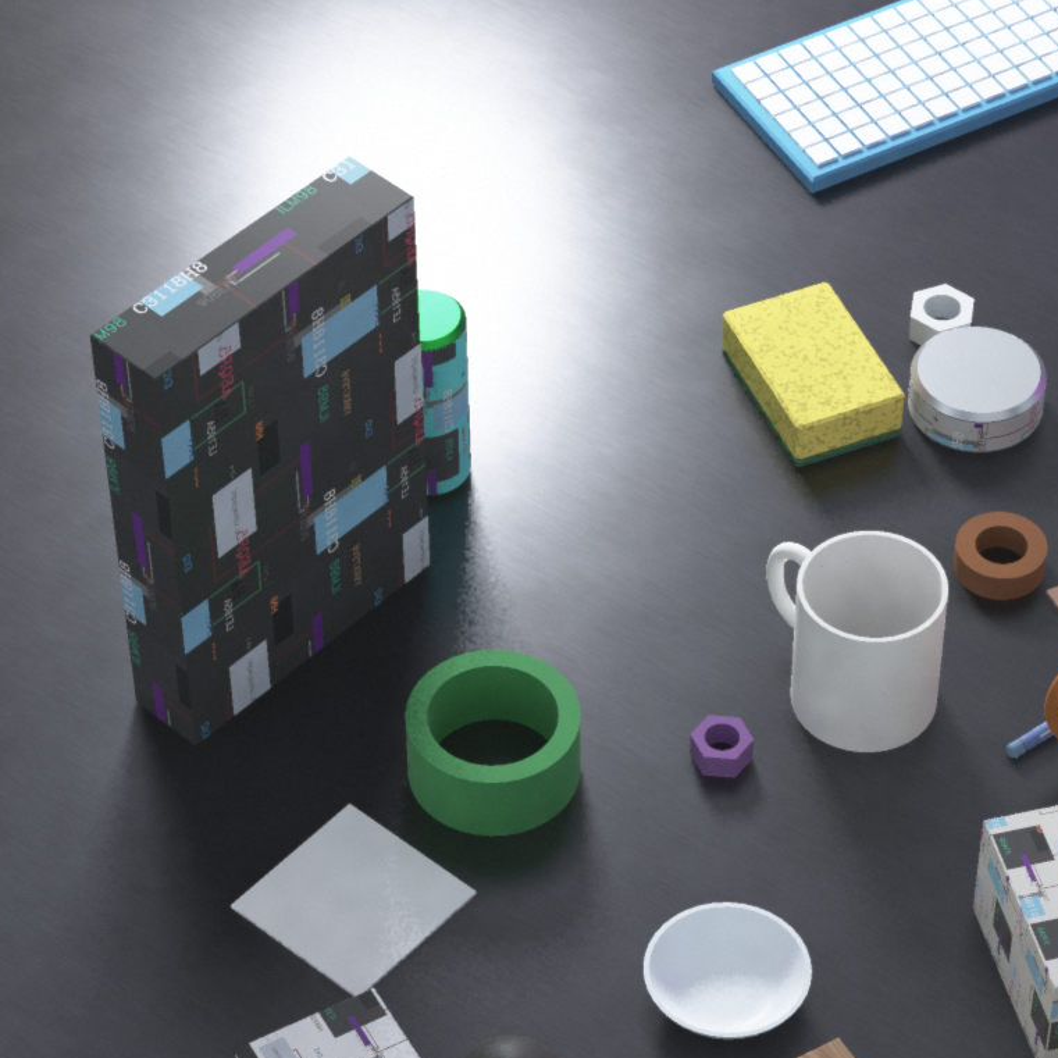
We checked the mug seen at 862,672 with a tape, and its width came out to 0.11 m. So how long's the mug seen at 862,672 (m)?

0.16

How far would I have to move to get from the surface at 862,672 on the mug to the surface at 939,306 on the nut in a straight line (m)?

0.46

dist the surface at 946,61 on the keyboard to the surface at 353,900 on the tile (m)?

0.99

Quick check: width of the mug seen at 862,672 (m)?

0.11

